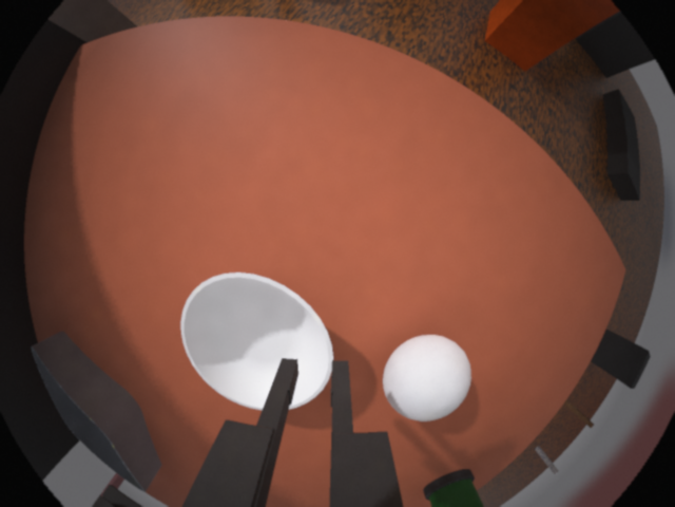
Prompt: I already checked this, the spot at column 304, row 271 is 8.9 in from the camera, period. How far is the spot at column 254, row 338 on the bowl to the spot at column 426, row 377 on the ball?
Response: 7 in

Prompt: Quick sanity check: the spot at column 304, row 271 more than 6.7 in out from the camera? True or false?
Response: true

